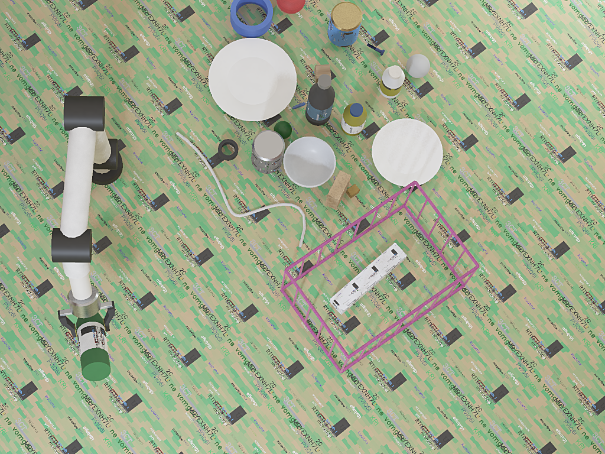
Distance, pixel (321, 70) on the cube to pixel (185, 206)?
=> 0.45m
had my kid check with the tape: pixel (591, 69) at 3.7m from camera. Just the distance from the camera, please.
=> 3.7m
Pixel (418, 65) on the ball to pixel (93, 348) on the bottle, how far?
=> 1.02m
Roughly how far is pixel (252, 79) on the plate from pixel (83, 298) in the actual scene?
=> 0.74m
